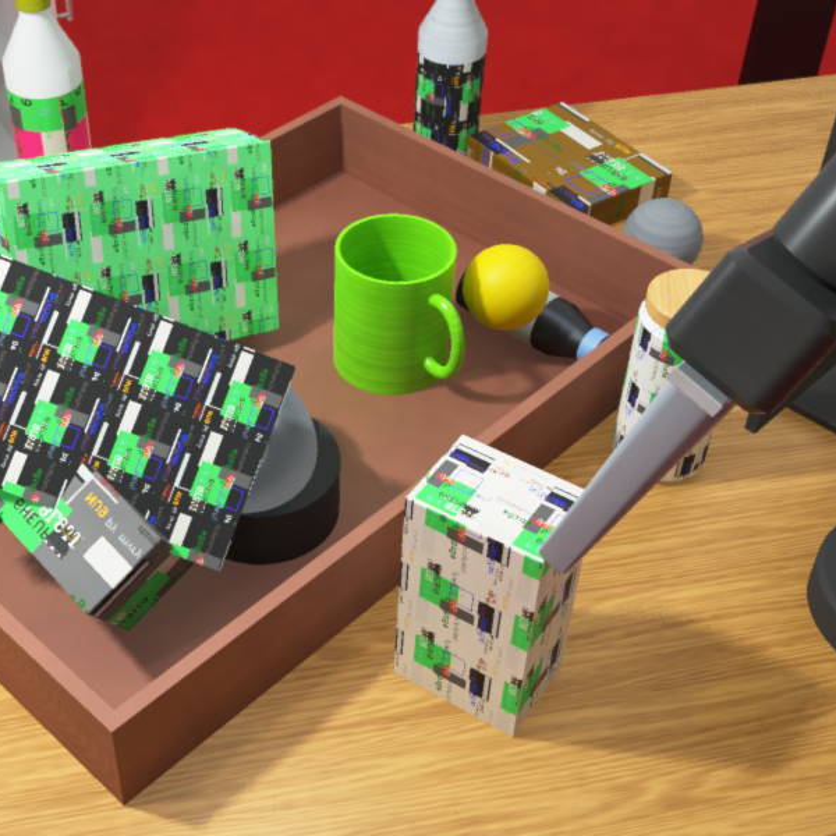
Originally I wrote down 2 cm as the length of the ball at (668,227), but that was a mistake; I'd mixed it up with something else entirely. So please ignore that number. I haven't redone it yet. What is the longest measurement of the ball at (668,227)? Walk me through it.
Depth ≈ 114.9 cm
Edge pixels: (635, 208), (702, 242)
Size in pixels = √((702 - 635)² + (242 - 208)²) = 75 px
Focal length ≈ 1360 px
Real size = depth · size in pixels / focal length = 114.9 · 75 / 1360 = 6.3 cm
